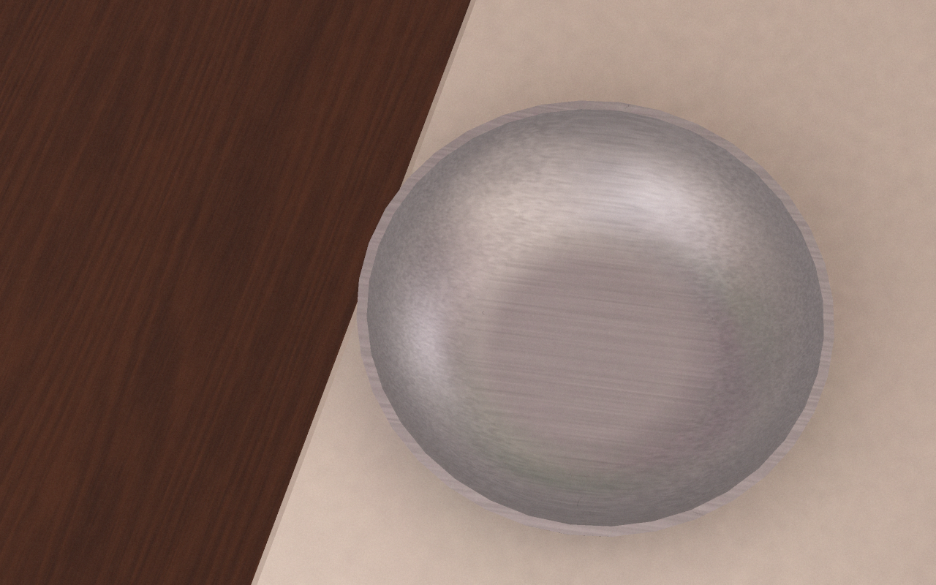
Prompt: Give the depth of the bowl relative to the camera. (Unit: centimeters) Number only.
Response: 67.5

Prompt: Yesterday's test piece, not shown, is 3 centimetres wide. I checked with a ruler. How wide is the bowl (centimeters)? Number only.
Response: 13.9

